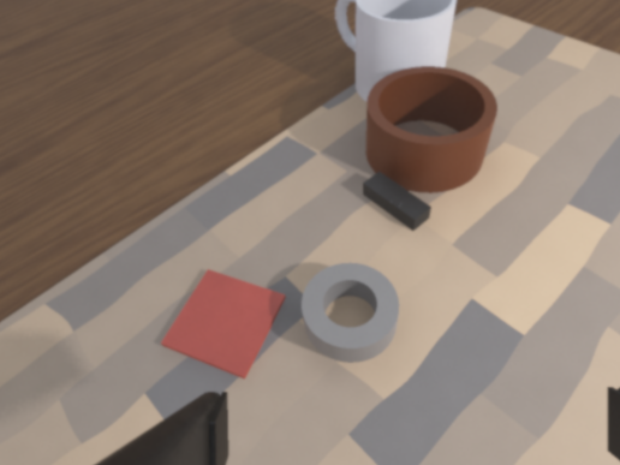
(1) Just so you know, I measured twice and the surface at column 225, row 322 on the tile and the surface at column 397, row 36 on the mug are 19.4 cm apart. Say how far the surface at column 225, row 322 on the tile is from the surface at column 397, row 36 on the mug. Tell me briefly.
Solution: 19.4 cm
